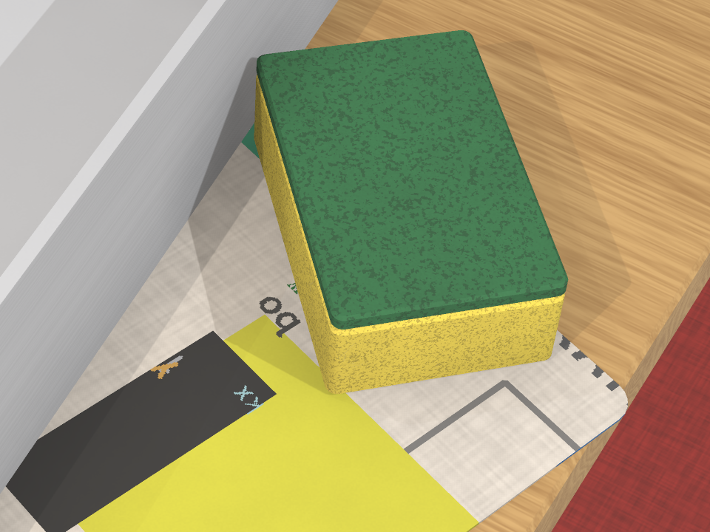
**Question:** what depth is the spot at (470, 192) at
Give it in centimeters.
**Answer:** Roughly 61.4cm.

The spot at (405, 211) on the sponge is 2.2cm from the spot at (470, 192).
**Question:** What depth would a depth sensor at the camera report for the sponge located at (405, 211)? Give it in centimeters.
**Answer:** 61.7cm from the camera.

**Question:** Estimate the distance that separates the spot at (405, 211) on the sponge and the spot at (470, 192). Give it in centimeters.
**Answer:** It's 2.2cm, as stated.

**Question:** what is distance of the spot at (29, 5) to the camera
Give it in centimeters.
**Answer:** The camera is 71.7cm from the spot at (29, 5).

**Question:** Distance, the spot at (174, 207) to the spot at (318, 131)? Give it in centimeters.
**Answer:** Straight line: 5.2cm.

